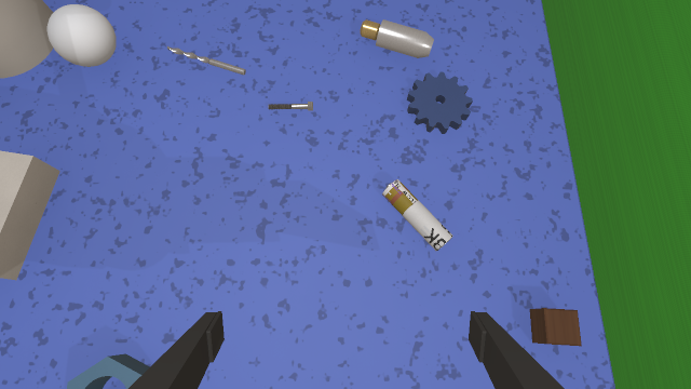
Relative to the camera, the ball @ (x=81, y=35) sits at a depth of 261 mm.
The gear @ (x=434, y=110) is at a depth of 280 mm.
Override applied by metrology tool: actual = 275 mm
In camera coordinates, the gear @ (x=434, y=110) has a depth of 275 mm.
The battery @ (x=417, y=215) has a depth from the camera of 246 mm.
